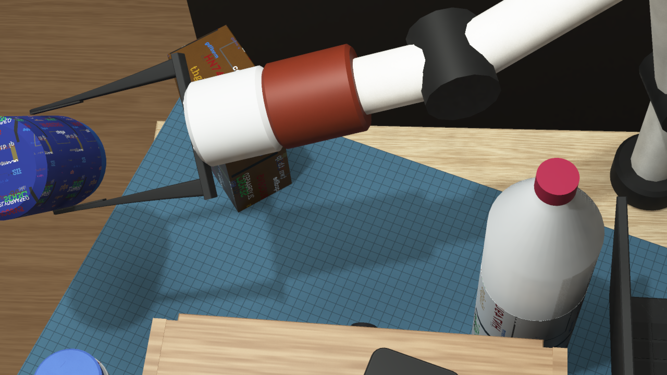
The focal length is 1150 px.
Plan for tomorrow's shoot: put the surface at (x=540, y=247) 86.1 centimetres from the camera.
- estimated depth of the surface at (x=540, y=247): 83.5 centimetres
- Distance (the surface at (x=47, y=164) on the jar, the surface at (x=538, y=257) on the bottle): 36.5 centimetres
